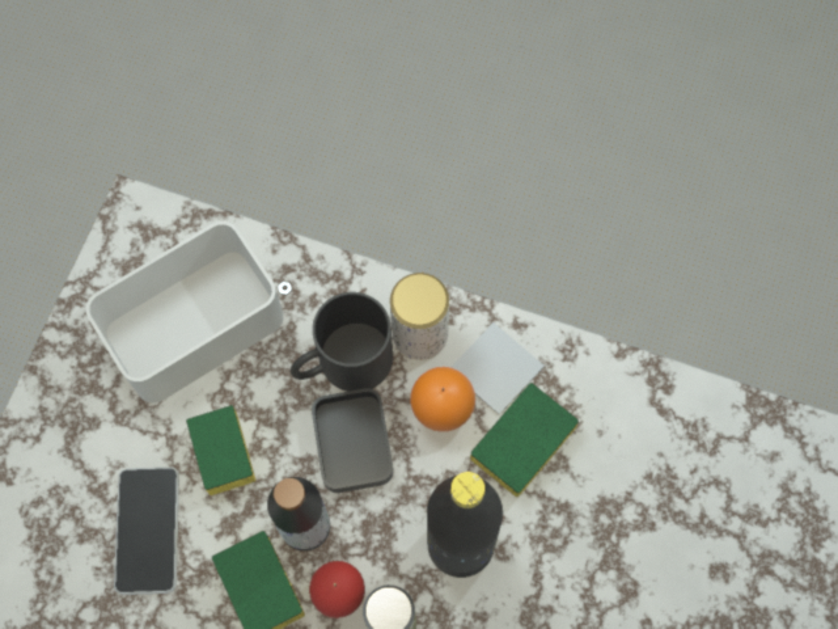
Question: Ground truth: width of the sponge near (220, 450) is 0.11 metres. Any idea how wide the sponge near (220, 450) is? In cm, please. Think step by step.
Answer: Actual size = 11.0 cm (as stated)
There's nothing to calculate: the width is 11.0 cm.
